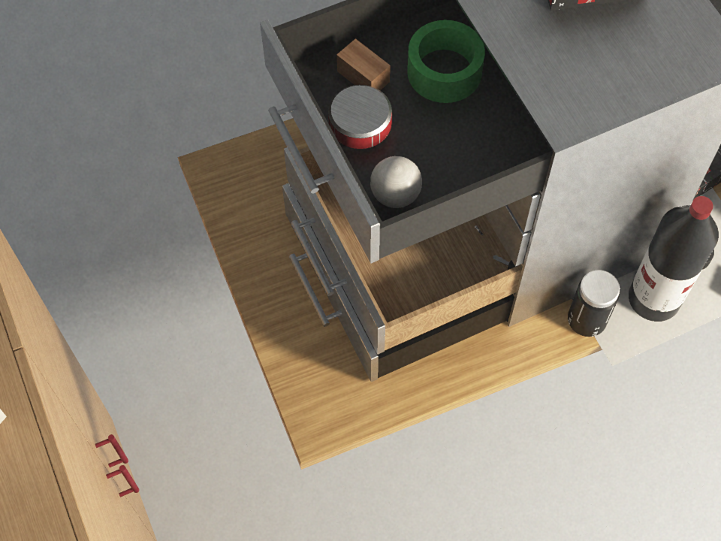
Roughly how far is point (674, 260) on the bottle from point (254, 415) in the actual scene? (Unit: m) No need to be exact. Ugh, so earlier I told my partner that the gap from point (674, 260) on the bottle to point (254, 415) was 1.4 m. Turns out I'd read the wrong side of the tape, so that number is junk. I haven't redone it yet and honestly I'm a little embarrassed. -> 1.3 m
